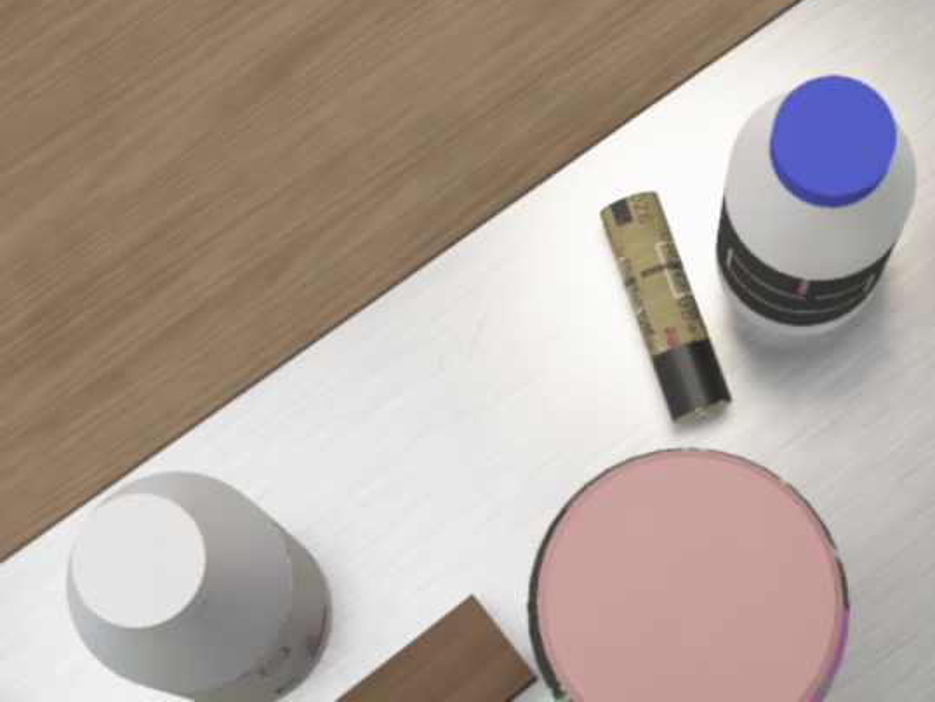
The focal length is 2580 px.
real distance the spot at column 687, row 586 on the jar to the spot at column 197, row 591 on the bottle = 125 millimetres.
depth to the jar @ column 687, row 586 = 631 millimetres.
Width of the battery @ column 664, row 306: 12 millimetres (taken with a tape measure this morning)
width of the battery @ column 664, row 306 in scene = 12 millimetres.
